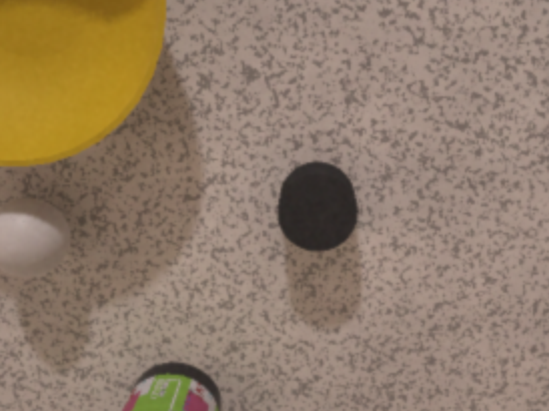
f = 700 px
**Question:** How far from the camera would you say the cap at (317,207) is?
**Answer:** About 0.36 metres from the camera.

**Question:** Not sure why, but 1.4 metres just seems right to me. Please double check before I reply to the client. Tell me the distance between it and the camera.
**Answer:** I'd say 0.36 metres.

